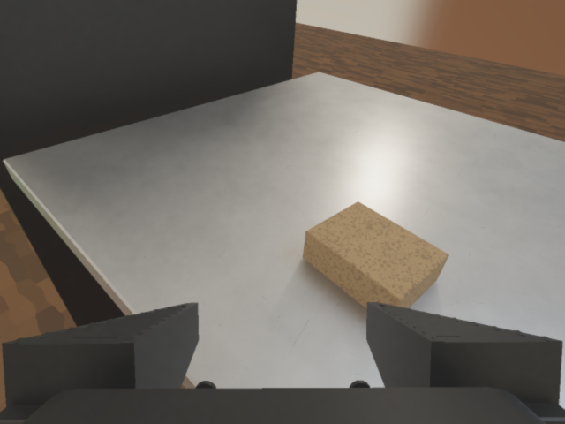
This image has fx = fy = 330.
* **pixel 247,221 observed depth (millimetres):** 339
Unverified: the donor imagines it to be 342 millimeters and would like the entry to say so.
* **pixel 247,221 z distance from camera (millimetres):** 339
